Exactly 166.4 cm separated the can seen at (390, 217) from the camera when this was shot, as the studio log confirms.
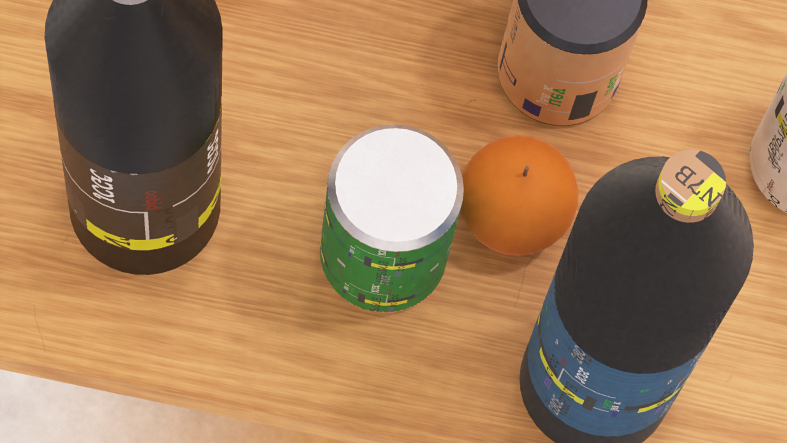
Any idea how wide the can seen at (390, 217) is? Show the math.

Depth = 166.4 cm (given)
Edge pixels: (325, 202), (453, 234)
Span in pixels = √((453 − 325)² + (234 − 202)²) = 132 px
Focal length ≈ 2500 px
Physical span = depth × span in pixels / focal length = 166.4 × 132 / 2500 = 8.8 cm
